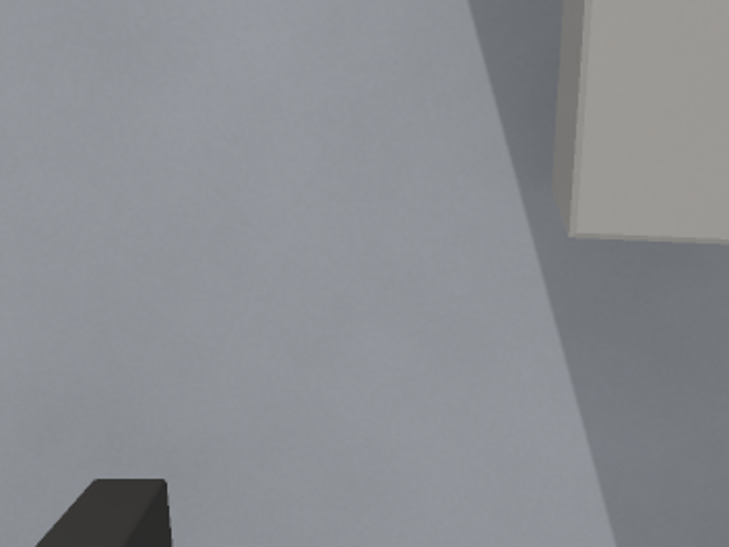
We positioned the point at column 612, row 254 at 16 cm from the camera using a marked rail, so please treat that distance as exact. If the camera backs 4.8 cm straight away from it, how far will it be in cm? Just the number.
20.8
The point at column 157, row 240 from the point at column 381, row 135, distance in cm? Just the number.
4.2
